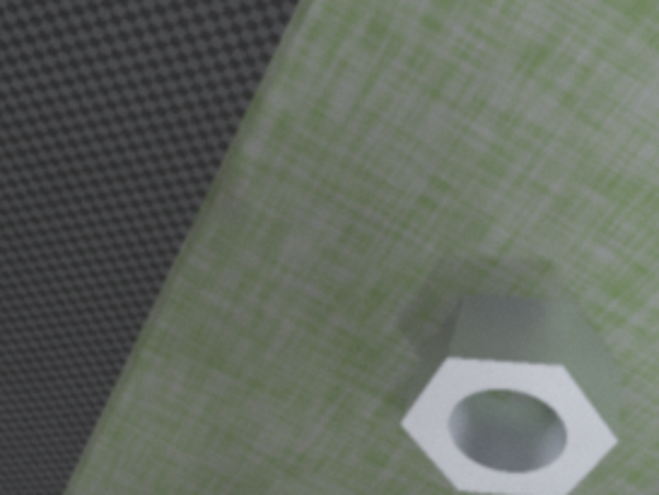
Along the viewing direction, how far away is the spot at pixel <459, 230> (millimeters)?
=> 165 millimeters
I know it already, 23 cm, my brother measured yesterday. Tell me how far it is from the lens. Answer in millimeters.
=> 230 millimeters
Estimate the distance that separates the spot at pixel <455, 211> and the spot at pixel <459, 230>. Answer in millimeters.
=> 5 millimeters
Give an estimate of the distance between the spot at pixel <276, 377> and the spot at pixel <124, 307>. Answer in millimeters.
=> 1801 millimeters
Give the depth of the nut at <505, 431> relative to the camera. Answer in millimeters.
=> 250 millimeters
